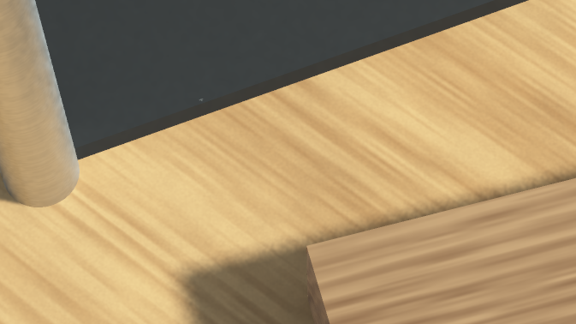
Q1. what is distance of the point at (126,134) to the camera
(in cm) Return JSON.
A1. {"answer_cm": 39.2}

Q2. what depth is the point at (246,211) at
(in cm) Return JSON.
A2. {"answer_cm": 38.7}

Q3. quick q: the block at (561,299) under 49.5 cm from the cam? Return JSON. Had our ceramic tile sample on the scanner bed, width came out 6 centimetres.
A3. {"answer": true}

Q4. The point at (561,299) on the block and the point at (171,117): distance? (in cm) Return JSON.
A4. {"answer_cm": 9.9}

